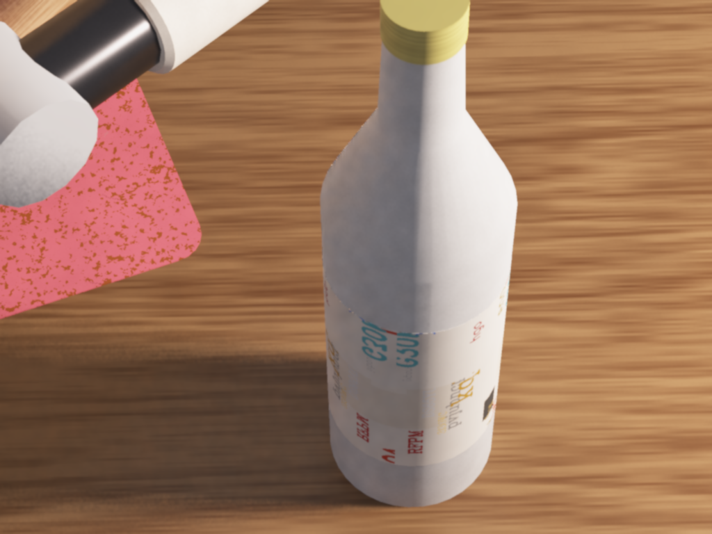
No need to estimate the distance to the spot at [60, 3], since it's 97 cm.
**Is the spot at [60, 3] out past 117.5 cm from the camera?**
no

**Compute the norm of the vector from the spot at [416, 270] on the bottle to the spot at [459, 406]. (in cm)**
It comes to 10.9 cm.

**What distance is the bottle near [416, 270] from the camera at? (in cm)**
It's 68.4 cm away.

